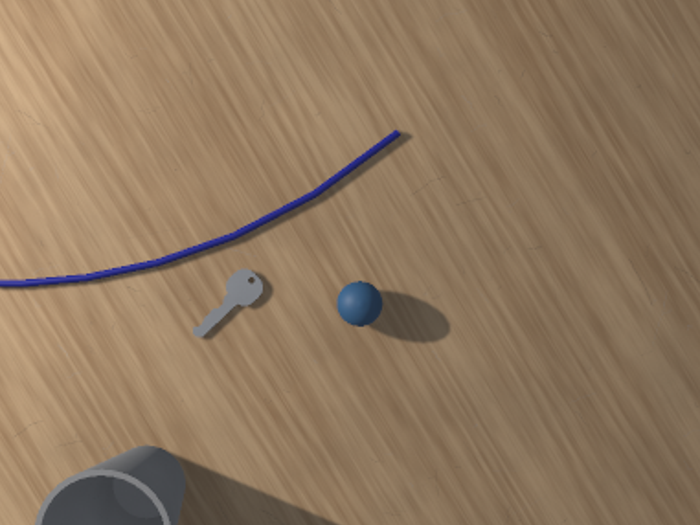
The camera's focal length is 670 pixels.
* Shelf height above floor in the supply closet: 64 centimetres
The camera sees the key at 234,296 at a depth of 39.9 centimetres.
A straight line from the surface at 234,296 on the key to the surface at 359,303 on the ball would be 7.7 centimetres long.
